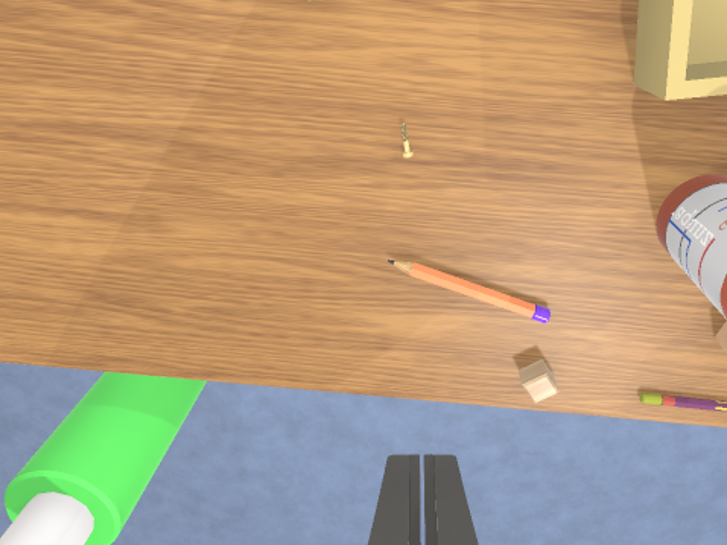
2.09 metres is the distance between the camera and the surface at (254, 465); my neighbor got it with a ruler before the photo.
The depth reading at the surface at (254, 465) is 2.09 metres.
